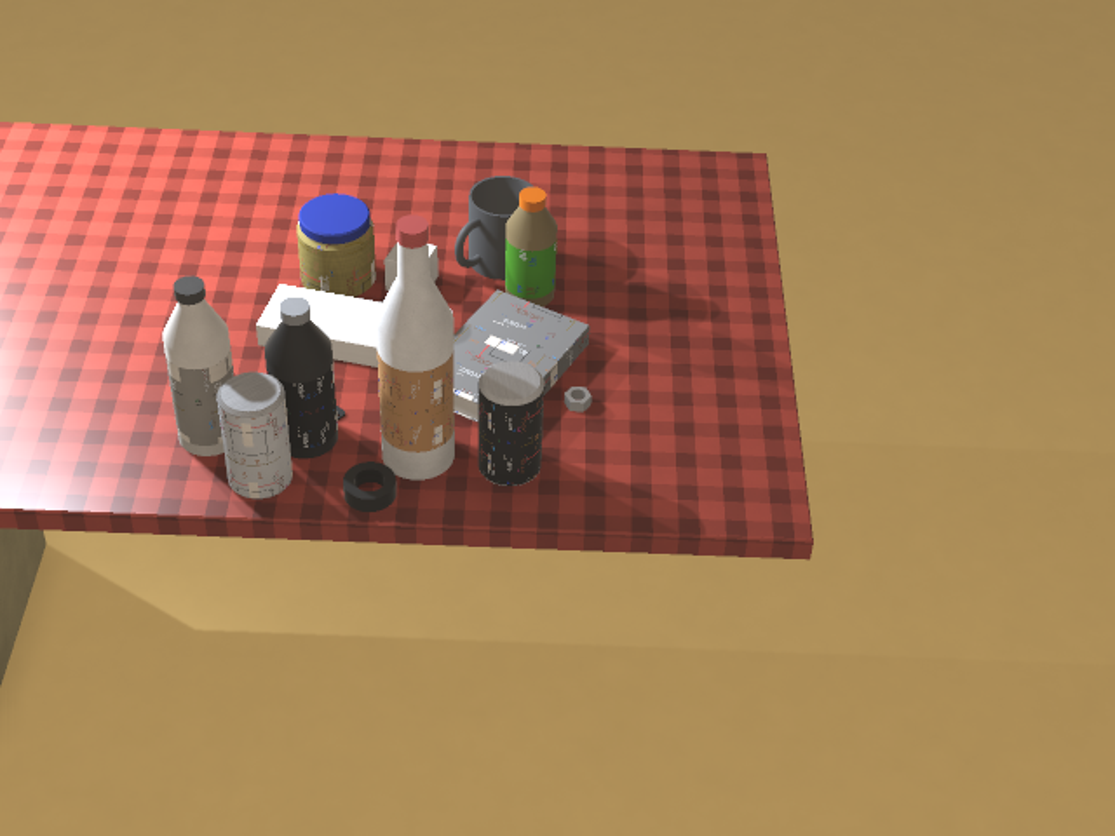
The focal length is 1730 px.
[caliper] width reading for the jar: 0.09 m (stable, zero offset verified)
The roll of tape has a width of 0.06 m.
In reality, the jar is 0.09 m wide.
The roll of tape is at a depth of 1.86 m.
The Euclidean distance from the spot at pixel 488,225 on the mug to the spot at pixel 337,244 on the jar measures 0.19 m.
